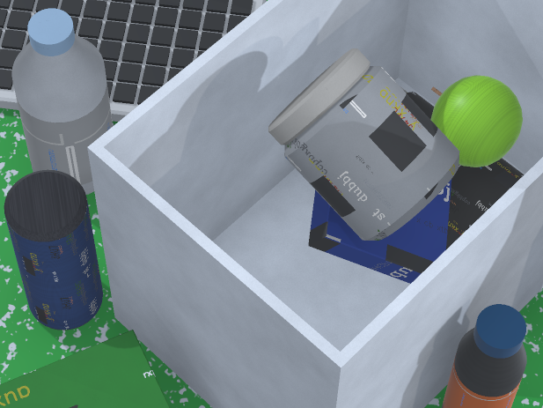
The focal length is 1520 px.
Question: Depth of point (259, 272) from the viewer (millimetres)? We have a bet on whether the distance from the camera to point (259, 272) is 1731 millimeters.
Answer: Around 1089 millimeters.

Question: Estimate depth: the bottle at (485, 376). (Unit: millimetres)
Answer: Around 941 millimeters.

